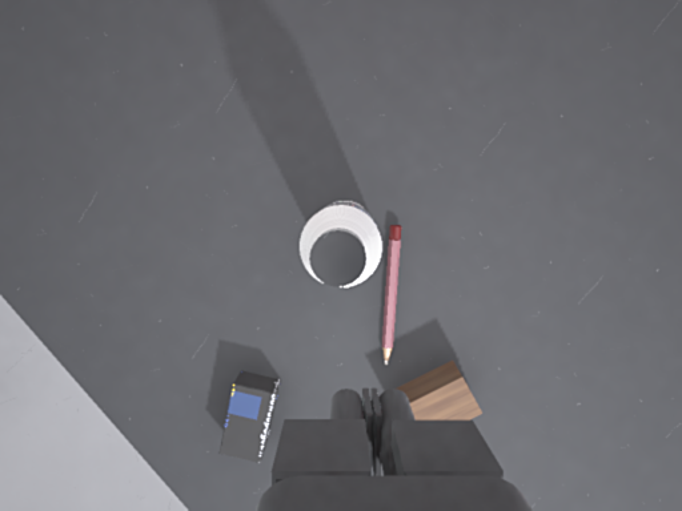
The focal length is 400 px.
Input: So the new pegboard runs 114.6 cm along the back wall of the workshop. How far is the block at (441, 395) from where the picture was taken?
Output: 32.5 cm.
